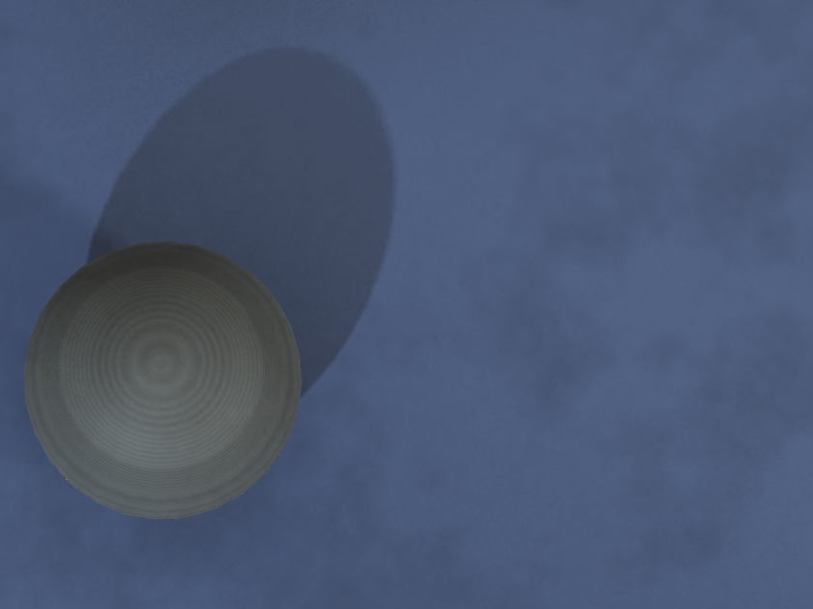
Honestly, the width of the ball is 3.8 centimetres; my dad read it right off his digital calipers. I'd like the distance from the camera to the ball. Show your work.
Real span = 3.8 cm (your figure)
Endpoints: (27, 357), (297, 402)
Span in pixels = sqrt((297 - 27)**2 + (402 - 357)**2) = 274 px
Focal length ~ 3030 px
Distance = focal length * real span / span in pixels = 3030 * 3.8 / 274 = 42.0 cm
